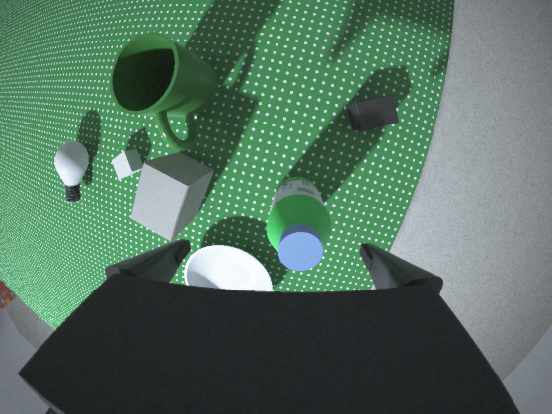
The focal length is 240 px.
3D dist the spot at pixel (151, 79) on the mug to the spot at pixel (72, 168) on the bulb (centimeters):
17
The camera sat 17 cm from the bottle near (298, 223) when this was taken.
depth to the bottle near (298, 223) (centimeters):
17
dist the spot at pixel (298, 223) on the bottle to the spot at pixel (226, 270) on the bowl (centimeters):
18
